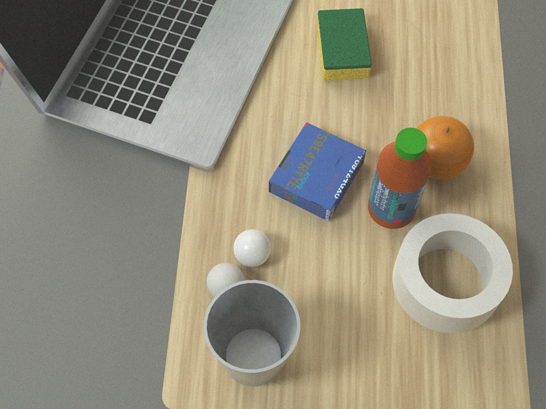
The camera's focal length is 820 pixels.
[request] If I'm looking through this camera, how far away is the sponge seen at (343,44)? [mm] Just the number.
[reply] 991
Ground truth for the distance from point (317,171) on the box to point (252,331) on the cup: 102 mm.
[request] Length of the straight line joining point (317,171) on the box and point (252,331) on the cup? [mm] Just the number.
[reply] 102
